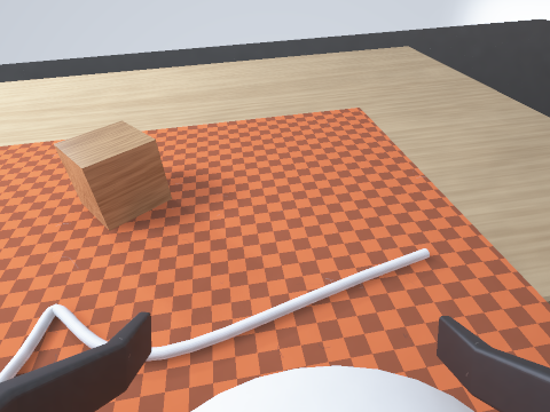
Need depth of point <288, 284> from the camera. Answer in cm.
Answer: 21.1 centimetres.
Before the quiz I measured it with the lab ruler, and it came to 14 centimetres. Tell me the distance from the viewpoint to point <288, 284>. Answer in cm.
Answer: 14 centimetres.
